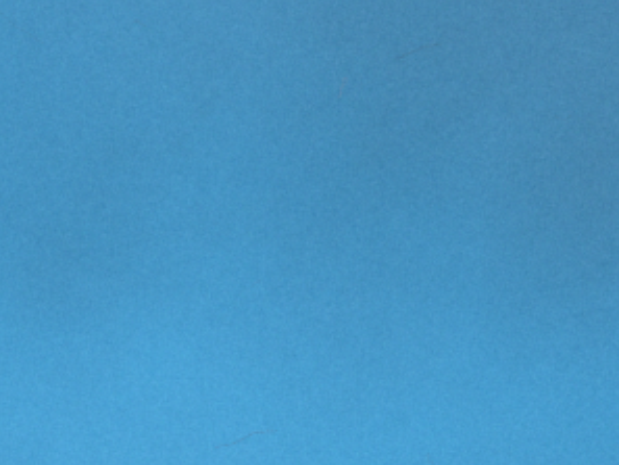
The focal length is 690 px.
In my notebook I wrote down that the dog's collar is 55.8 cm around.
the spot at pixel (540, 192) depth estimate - 21.8 cm.
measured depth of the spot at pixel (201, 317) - 20.3 cm.
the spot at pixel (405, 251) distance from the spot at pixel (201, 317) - 6.4 cm.
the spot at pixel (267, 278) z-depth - 20.7 cm.
